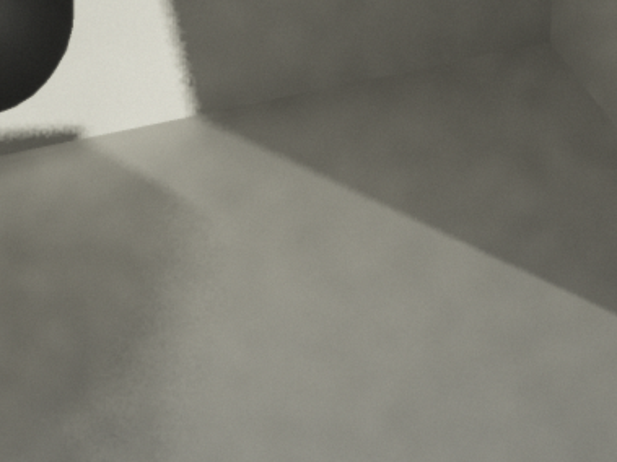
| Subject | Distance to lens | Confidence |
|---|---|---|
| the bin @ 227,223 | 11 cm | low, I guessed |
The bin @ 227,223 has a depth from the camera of 13.8 cm.
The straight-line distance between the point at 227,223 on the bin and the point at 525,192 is 4.4 cm.
